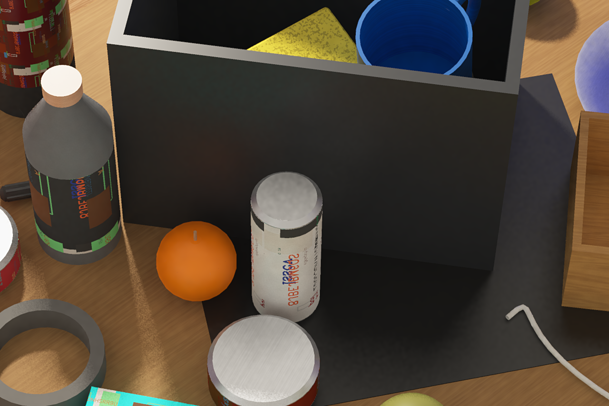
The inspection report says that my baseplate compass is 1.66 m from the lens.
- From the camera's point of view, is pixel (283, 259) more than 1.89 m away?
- No.
